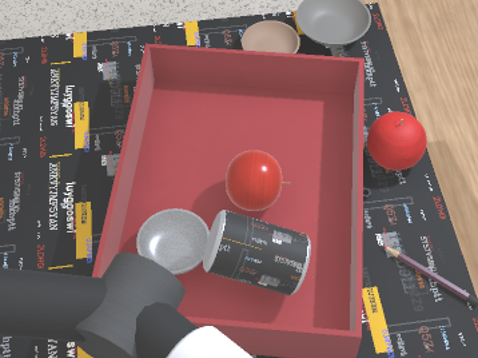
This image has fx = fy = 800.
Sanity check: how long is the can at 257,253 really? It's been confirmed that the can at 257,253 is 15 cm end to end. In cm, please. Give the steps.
True size ≈ 15.0 cm (your figure)
There's nothing to calculate: the length is 15.0 cm.
